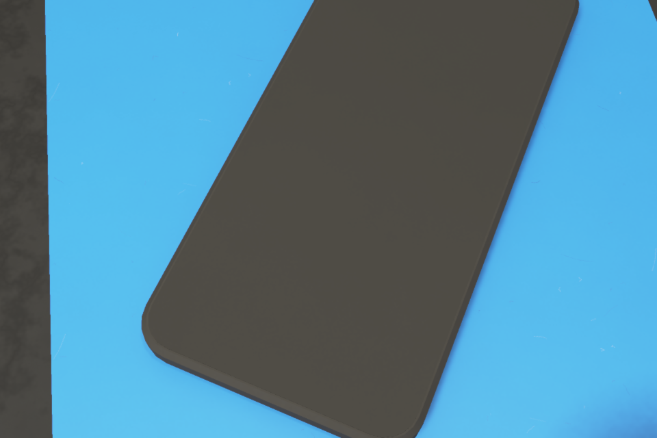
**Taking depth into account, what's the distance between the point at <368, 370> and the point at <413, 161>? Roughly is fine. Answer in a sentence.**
It's about 0.06m.

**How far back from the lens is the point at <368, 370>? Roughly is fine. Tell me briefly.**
Close to 0.21m.

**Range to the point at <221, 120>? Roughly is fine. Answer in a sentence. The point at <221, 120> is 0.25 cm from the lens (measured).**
That 0.25 cm doesn't fit this picture. I'd estimate 0.25m.

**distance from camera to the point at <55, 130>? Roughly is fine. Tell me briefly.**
0.25m or so.

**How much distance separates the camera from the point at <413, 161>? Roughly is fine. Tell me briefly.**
0.24m from the camera.

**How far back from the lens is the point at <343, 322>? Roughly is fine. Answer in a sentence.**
The point at <343, 322> sits about 0.22m away.

